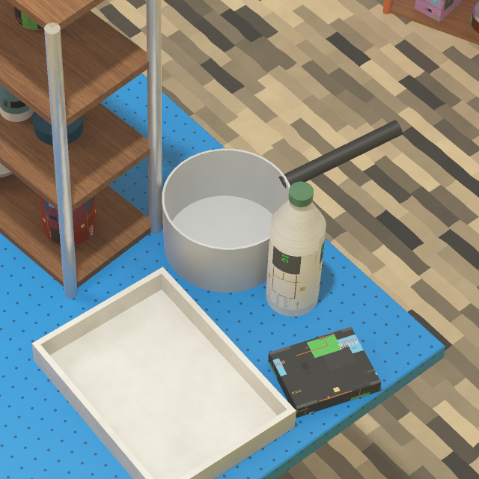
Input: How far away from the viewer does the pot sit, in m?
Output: That's 2.47 metres.
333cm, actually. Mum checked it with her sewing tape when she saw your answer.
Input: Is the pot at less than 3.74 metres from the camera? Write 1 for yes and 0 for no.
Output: 1
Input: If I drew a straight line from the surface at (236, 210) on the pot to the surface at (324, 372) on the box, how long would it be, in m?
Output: 0.4 metres
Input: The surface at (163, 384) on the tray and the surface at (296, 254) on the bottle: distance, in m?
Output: 0.32 metres
